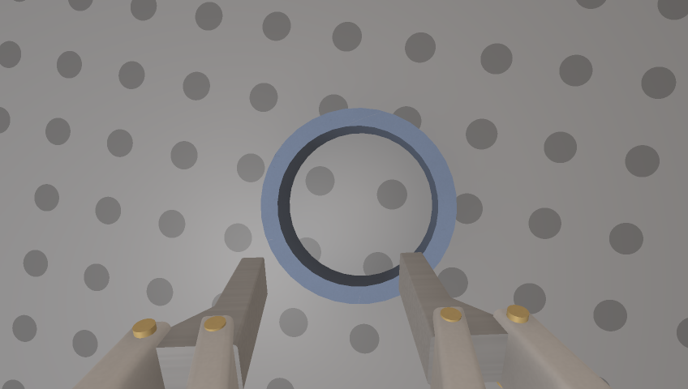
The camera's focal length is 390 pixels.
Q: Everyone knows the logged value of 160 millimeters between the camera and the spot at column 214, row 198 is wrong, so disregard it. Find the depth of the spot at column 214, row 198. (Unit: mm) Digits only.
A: 216
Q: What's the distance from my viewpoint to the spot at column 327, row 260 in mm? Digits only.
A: 209
